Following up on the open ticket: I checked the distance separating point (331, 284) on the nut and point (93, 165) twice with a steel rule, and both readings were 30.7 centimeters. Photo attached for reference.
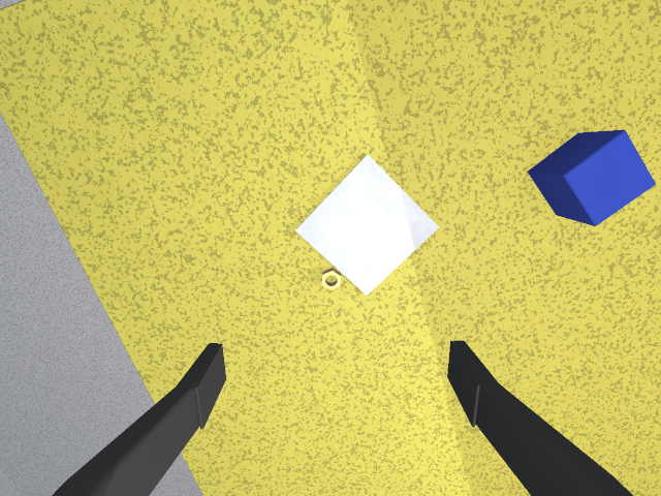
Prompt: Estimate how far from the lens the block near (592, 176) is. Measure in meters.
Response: Depth: 0.336 m.

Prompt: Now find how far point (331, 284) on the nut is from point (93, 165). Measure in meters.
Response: It comes to 0.307 m.

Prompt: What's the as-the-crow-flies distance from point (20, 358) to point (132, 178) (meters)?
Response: It comes to 1.762 m.

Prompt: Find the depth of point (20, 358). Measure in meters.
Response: 1.571 m from the camera.

